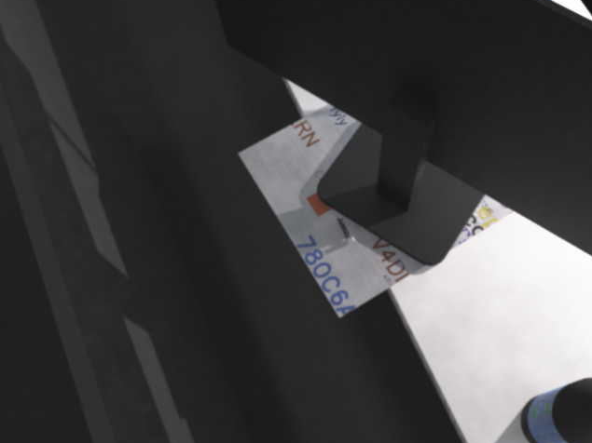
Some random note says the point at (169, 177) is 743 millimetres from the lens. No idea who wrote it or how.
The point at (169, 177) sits 2039 millimetres from the camera.
